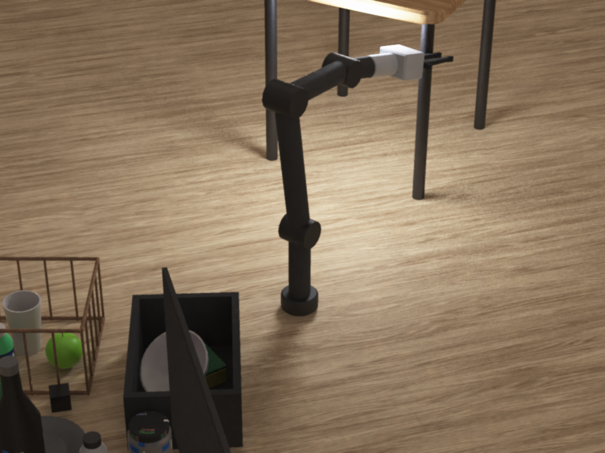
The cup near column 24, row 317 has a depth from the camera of 2.49 metres.
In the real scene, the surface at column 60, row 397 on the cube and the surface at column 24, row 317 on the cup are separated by 0.19 metres, point to point.
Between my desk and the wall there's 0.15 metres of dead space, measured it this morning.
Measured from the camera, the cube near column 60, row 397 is 2.39 metres away.
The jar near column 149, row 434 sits 2.22 metres from the camera.
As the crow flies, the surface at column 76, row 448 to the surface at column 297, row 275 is 0.57 metres.
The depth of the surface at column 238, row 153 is 3.21 metres.
